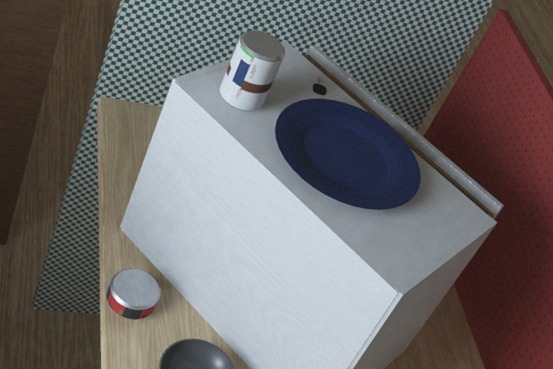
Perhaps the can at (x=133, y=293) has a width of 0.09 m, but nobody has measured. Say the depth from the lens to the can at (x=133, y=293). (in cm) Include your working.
Actual size ≈ 8.3 cm
Edge pixels: (109, 286), (157, 302)
Size in the image = √((157 - 109)² + (302 - 286)²) = 51 px
Focal length ≈ 910 px
Distance from the camera = focal length · actual size / size in the image = 910 · 8.3 / 51 = 148.1 cm
